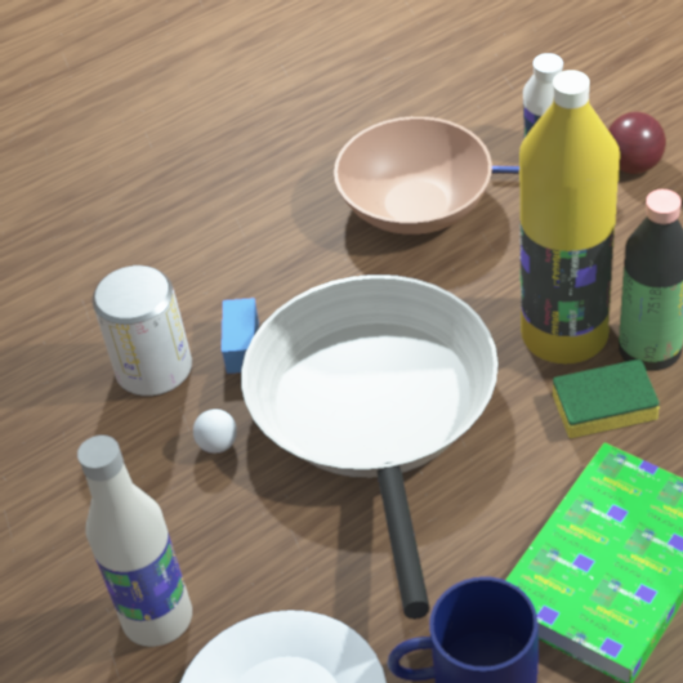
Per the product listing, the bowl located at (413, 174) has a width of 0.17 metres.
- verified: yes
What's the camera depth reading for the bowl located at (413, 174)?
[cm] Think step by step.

Physical size ~ 17.0 cm (from the question)
Opposite edges: (335, 175), (489, 175)
Size in pixels = 489 - 335 = 154 px
Focal length ~ 1510 px
Depth = focal length * physical size / size in pixels = 1510 * 17.0 / 154 = 166.7 cm
